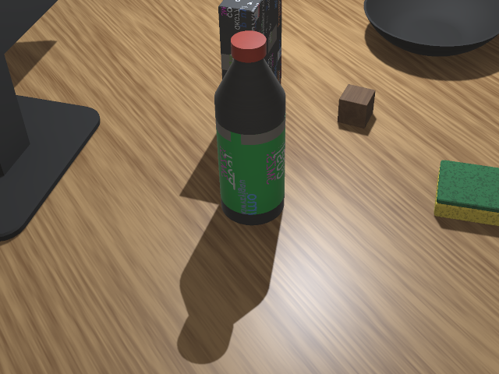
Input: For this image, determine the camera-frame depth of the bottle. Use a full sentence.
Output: The z-distance from the camera to the bottle is 64 cm.
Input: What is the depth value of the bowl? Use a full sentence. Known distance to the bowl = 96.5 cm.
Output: The bowl has a depth from the camera of 96.5 cm.
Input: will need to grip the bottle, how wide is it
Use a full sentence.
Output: The bottle measures 6.1 cm across.
